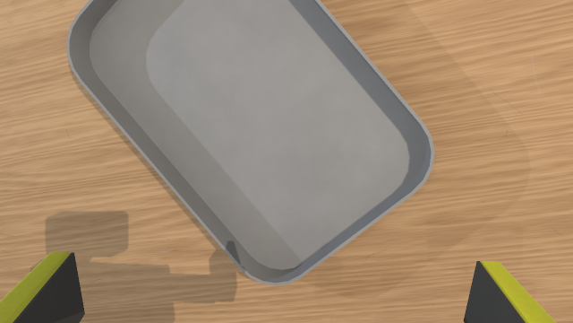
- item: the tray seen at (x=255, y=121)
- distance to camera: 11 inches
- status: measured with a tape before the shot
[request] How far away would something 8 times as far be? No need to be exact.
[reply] 88 inches
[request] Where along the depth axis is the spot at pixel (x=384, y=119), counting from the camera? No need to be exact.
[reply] approx. 10 inches
